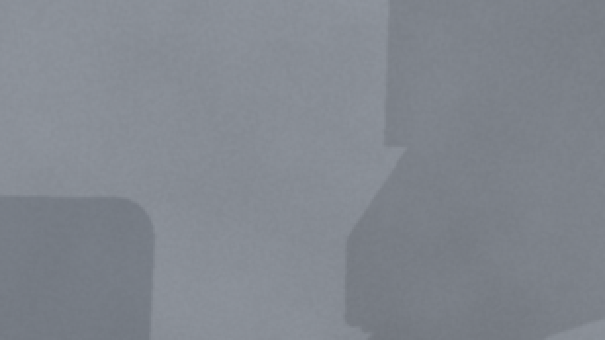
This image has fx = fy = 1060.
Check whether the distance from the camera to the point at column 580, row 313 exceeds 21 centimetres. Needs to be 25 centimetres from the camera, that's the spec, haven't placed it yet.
no
